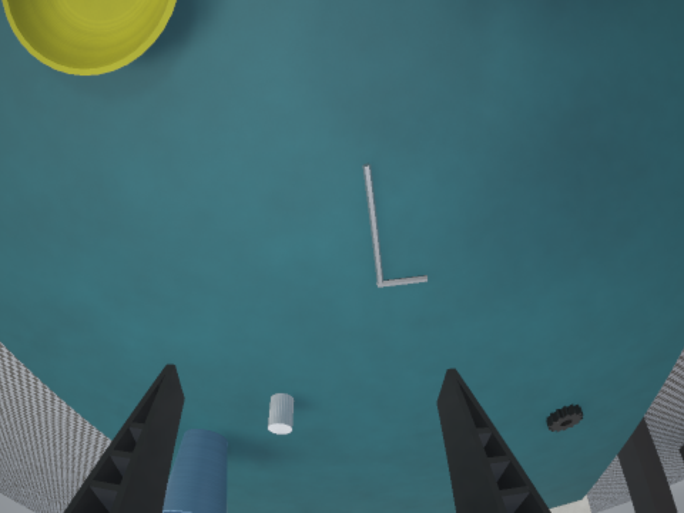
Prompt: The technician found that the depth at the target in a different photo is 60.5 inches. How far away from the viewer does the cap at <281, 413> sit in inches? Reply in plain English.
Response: Depth: 13.2 inches.

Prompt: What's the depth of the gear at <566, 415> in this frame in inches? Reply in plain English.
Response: The depth is 15.1 inches.

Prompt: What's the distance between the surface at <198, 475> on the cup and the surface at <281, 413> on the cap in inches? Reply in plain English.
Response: Straight line: 4.5 inches.

